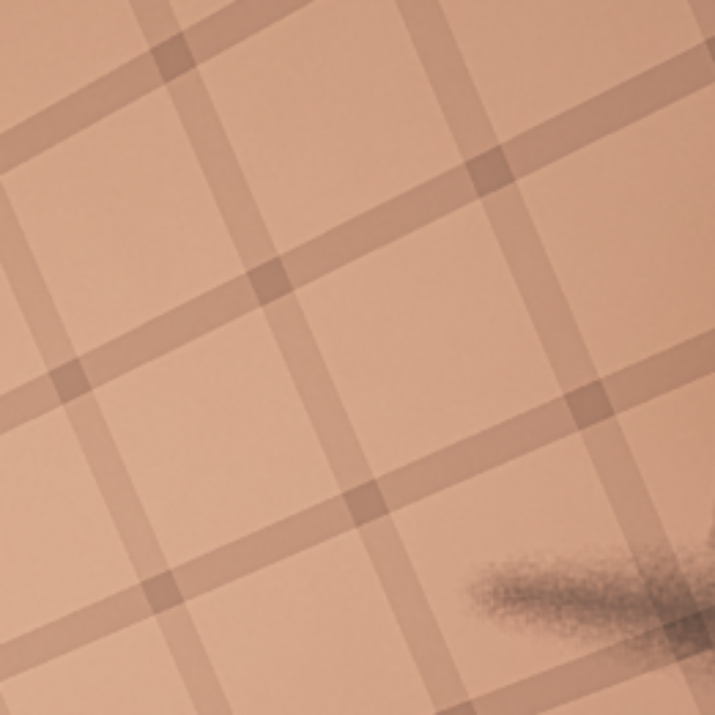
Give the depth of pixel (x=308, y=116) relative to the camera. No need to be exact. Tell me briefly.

In camera coordinates, pixel (x=308, y=116) has a depth of 19 centimeters.

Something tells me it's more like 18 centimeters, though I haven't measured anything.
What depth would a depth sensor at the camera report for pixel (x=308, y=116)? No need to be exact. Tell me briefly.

Relative to the camera, pixel (x=308, y=116) sits at a depth of 19 centimeters.

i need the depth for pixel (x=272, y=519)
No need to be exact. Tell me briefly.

The depth of pixel (x=272, y=519) is 19 centimeters.

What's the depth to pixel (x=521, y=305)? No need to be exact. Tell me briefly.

The distance from the camera to pixel (x=521, y=305) is 18 centimeters.

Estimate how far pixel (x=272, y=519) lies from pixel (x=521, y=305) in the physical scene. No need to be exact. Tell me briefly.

Straight-line distance, pixel (x=521, y=305) to pixel (x=272, y=519): 6 centimeters.

